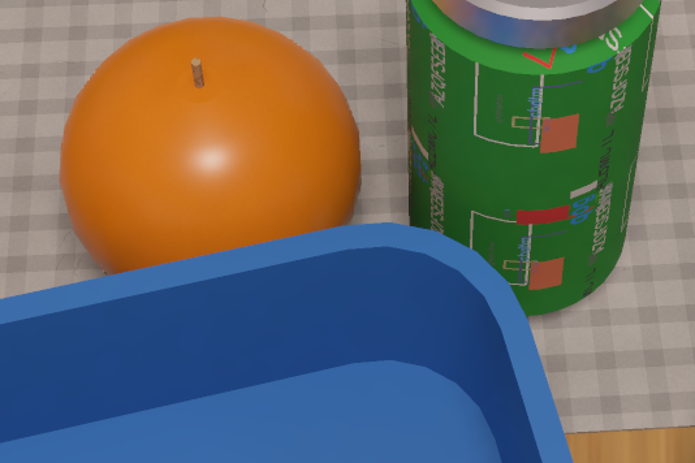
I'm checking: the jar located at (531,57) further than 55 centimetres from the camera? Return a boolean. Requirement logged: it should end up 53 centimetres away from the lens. False.
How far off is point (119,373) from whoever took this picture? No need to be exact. Approximately 55 centimetres.
